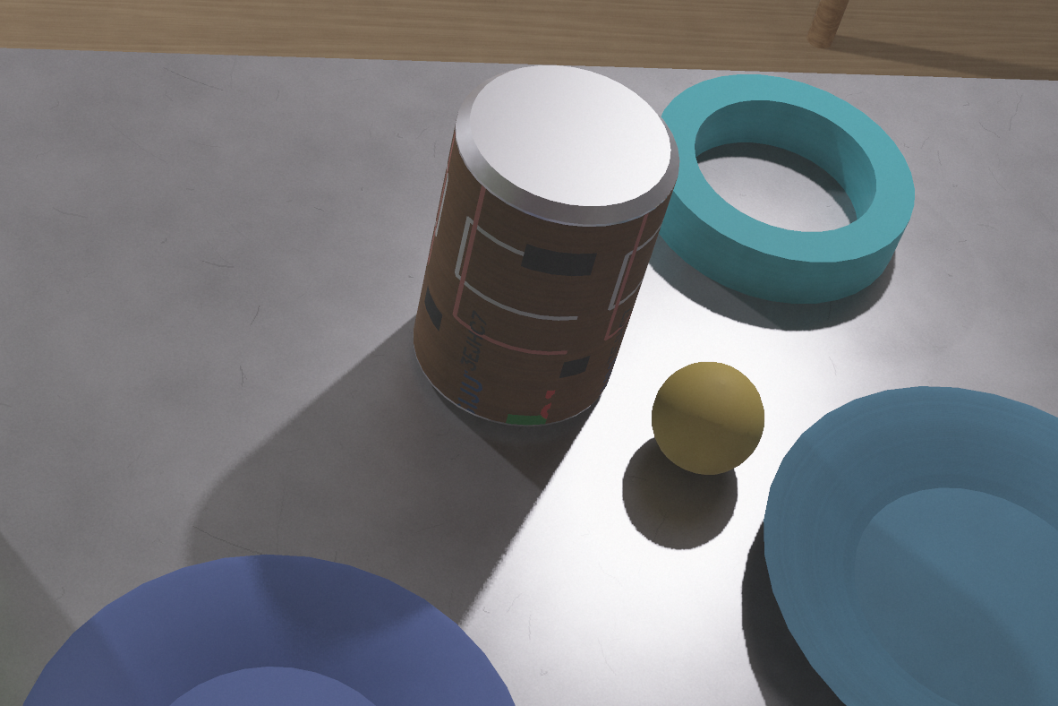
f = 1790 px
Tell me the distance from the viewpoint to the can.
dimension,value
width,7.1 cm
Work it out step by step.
Real size = 7.1 cm, as given
Opposite edges: (435, 223), (645, 268)
Apparent size = sqrt((645 - 435)^2 + (268 - 223)^2) = 215 px
Distance = focal length * real size / apparent size = 1790 * 7.1 / 215 = 59.1 cm
